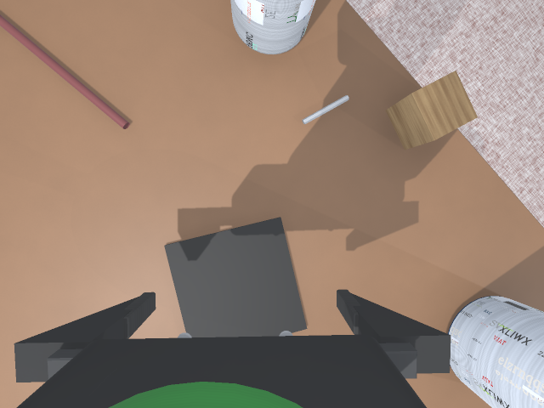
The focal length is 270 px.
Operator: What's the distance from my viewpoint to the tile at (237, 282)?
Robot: around 19.4 cm
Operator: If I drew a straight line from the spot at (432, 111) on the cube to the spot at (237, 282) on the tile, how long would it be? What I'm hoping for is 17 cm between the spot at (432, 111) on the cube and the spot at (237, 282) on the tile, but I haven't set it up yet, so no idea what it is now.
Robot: around 17.1 cm
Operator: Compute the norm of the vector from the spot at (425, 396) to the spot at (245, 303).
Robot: around 15.9 cm
